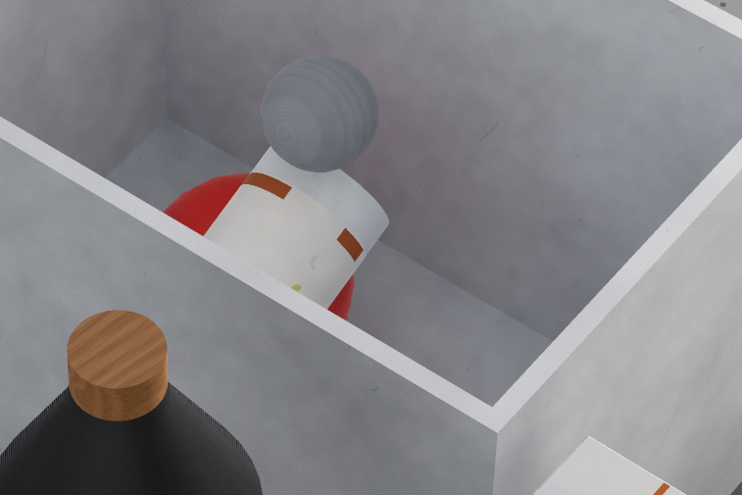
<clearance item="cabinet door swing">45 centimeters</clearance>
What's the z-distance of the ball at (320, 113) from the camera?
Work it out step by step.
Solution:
True size ≈ 4.1 cm
Edges: (274, 79), (365, 148)
Apparent size = sqrt((365 - 274)^2 + (148 - 79)^2) = 114 px
Focal length ≈ 3900 px
Distance from the camera = focal length * true size / apparent size = 3900 * 4.1 / 114 = 140.3 cm
